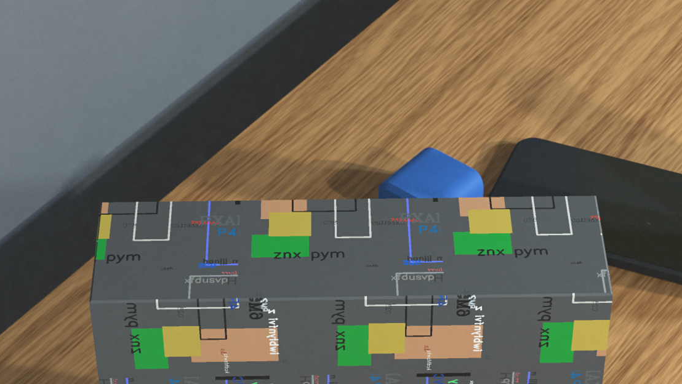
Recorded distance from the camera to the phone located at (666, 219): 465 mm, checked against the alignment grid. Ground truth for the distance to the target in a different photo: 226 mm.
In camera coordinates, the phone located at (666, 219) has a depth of 465 mm.
